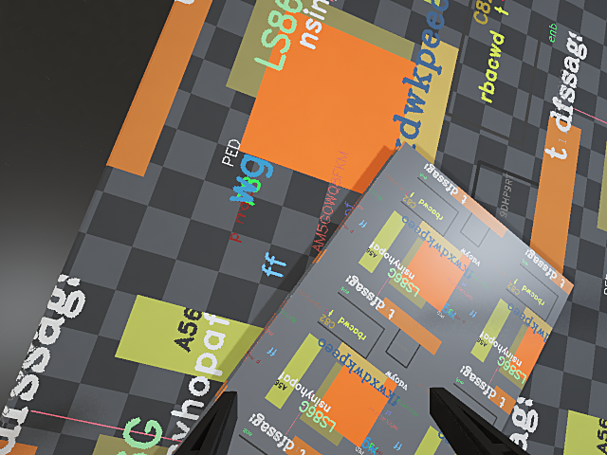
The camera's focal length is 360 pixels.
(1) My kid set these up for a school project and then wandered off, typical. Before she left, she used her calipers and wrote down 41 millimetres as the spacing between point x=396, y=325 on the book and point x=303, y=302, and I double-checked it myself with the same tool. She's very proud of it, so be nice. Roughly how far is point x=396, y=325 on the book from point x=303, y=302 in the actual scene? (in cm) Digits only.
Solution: 4.1
